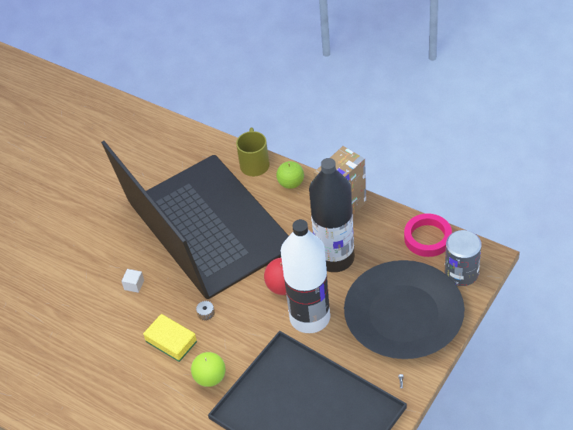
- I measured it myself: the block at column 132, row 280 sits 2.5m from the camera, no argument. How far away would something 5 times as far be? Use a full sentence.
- That would be 12.5m.
